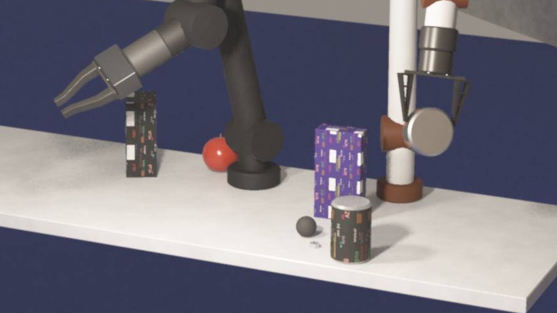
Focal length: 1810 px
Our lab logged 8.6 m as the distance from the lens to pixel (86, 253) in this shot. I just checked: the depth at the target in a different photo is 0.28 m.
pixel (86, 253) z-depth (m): 8.6
